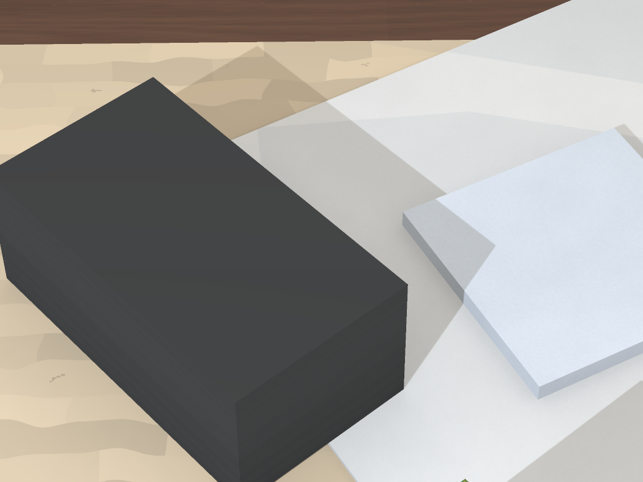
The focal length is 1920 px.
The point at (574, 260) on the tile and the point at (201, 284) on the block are 12.1 centimetres apart.
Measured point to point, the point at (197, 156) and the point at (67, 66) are 11.2 centimetres apart.
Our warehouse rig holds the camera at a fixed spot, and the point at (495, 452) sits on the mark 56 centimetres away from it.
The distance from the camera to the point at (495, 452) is 56 centimetres.
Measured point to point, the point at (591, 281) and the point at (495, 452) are 7 centimetres apart.
